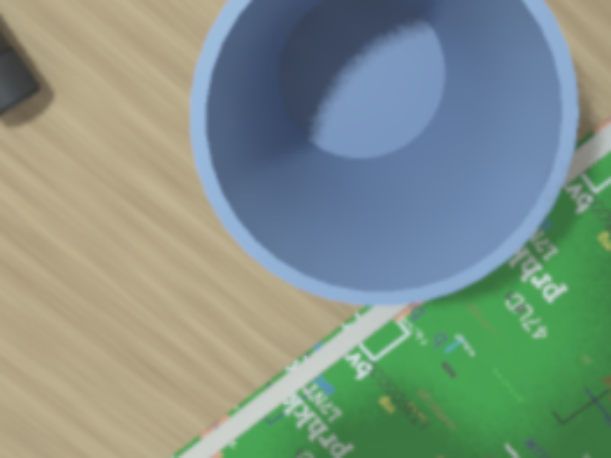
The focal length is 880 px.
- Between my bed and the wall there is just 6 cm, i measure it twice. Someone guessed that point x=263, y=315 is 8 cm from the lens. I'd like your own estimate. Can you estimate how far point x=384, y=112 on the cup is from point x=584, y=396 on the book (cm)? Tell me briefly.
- Around 9.8cm, point to point.
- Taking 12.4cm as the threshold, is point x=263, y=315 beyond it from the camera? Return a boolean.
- True
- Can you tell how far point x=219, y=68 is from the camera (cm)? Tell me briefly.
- Maybe 16.9cm.
